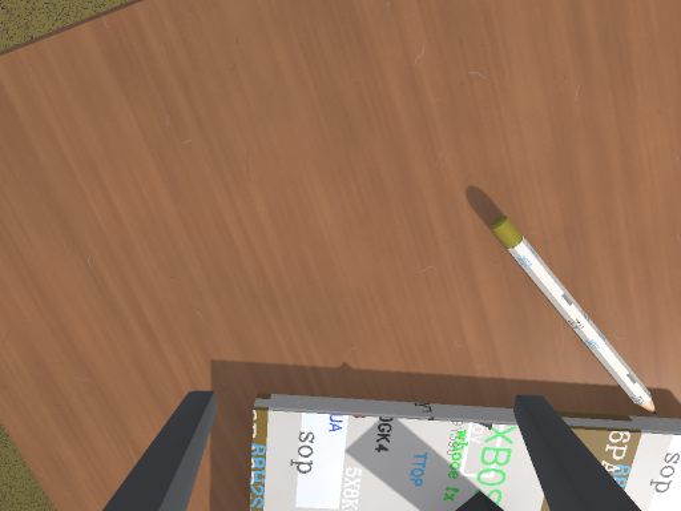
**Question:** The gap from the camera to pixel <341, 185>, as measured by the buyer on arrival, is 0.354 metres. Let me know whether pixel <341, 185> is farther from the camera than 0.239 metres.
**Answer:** Yes

